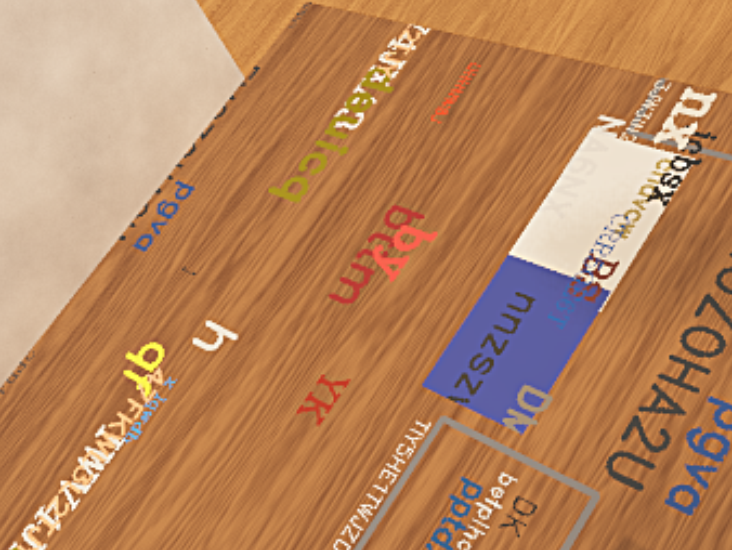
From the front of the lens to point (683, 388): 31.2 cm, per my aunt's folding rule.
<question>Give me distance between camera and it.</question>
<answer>The depth is 31.2 cm.</answer>
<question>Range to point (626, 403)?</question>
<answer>It's 31.6 cm away.</answer>
